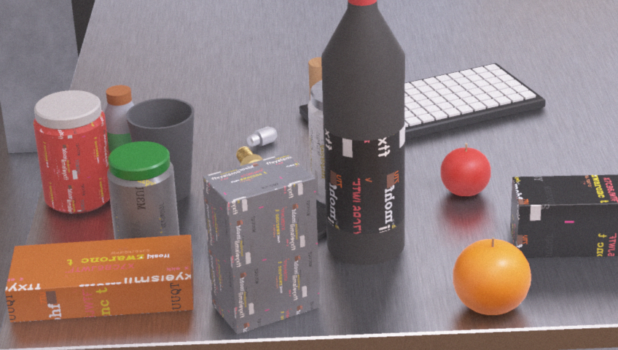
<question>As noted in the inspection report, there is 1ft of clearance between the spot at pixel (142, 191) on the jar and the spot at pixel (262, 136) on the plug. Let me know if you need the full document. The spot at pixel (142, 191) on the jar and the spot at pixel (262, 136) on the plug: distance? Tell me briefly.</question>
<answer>From what you told me, 1ft.</answer>
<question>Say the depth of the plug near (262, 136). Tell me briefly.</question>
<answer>6ft.</answer>
